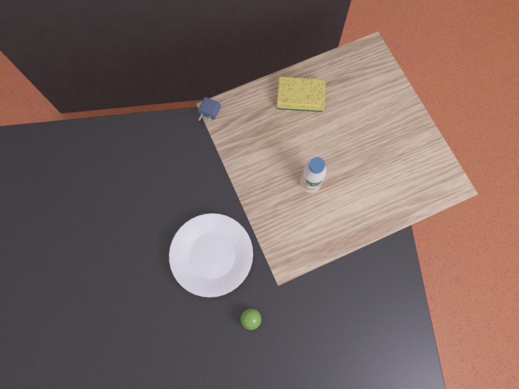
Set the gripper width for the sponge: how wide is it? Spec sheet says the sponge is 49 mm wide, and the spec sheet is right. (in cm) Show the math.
Physical size = 4.9 cm (as stated)
Answer: 4.9 cm
